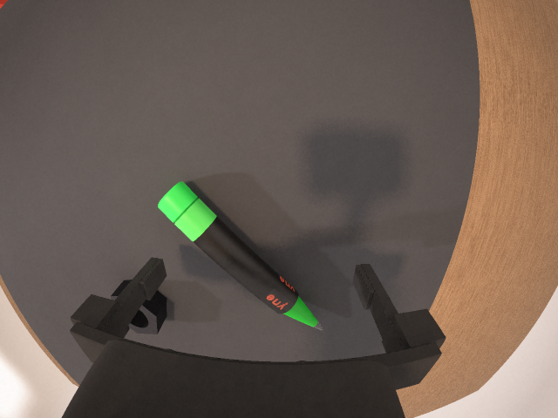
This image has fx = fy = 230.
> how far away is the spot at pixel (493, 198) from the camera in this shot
1085 mm
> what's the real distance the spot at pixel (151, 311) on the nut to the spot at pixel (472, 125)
242 mm
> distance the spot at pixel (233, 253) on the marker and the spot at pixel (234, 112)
71 mm
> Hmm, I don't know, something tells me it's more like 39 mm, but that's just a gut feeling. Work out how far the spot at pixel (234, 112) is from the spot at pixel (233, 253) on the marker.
71 mm
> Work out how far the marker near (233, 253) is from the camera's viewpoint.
115 mm
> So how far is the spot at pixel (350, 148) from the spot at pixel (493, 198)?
1698 mm
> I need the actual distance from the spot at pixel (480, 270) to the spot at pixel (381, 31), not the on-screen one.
2026 mm
